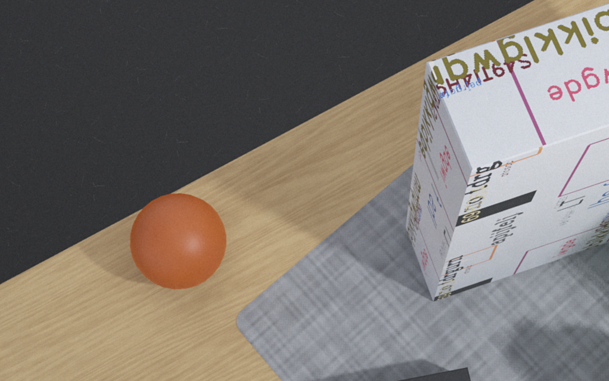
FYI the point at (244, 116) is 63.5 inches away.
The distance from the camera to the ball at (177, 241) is 25.8 inches.
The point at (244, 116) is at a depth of 63.5 inches.
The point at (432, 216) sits 22.8 inches from the camera.
